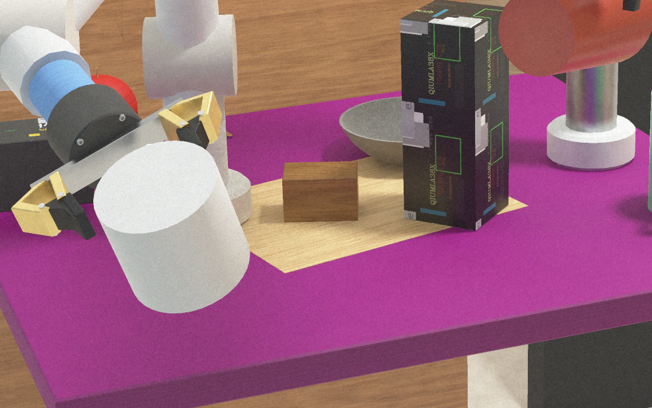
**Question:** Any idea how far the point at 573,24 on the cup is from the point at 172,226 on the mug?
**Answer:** 33.2 cm

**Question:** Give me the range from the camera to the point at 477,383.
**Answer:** 323.8 cm

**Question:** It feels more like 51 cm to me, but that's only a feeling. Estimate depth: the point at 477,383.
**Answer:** 323.8 cm

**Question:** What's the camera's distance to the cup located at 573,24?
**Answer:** 131.7 cm

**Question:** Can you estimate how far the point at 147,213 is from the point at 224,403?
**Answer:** 128.4 cm

